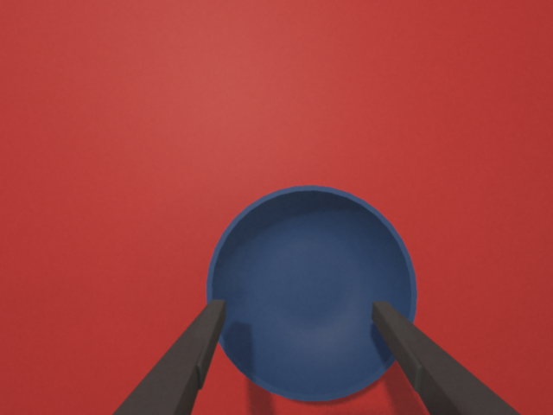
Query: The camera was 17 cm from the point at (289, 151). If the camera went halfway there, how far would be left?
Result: That would be 8.5 cm.
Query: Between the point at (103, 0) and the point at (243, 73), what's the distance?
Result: I get 11.7 cm.
